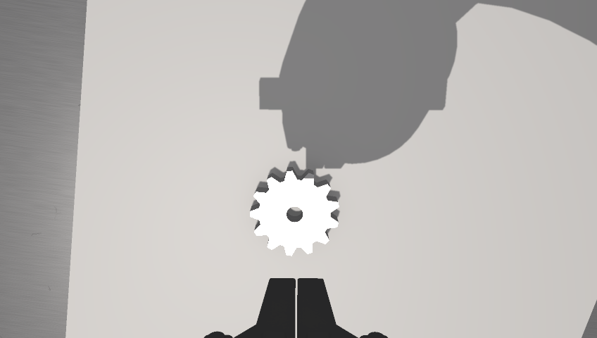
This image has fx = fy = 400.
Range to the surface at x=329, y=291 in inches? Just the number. 9.6
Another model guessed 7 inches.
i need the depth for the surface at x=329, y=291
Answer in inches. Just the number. 9.6
